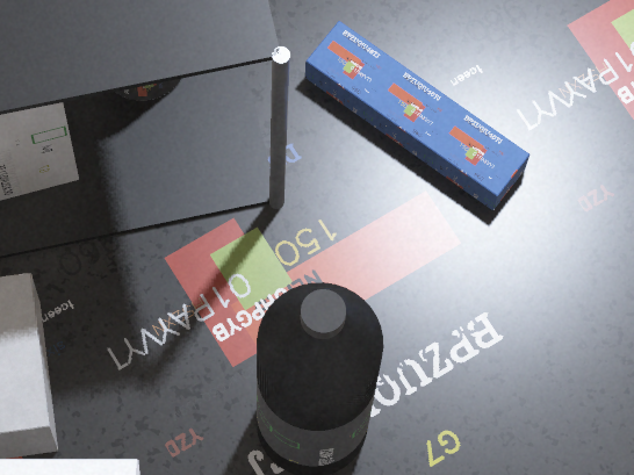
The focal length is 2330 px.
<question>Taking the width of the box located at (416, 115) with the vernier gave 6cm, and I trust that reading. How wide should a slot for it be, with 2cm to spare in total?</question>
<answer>8cm.</answer>
